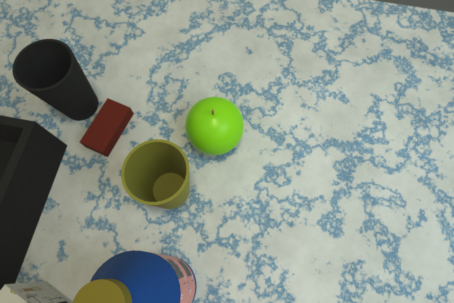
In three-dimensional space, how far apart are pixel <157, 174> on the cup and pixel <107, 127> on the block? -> ~9.1cm
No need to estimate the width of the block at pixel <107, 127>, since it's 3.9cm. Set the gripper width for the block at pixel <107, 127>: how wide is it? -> 3.9cm
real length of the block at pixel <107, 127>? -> ~7cm
